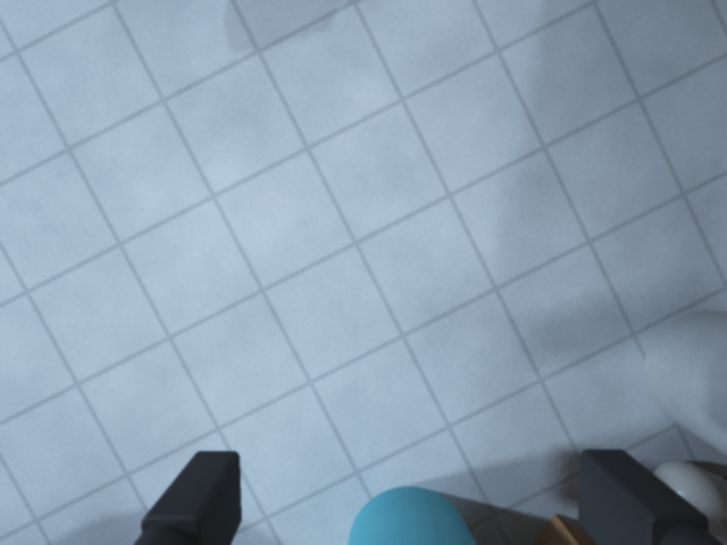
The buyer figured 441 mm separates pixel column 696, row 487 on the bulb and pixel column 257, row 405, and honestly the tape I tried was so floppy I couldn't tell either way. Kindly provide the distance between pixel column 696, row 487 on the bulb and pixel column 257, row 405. ~162 mm
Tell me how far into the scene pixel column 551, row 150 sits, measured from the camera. ~152 mm
